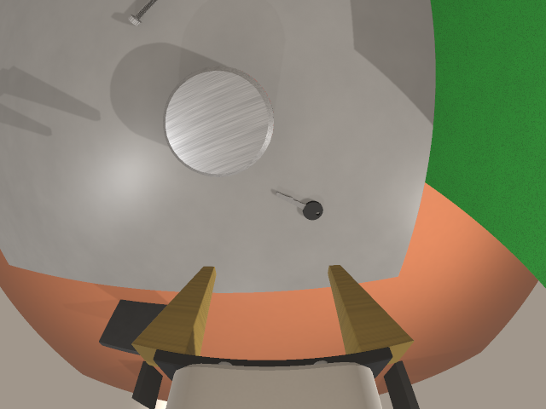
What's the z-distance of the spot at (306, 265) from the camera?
around 26 centimetres

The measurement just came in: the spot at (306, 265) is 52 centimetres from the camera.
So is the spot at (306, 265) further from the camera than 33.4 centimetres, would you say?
yes

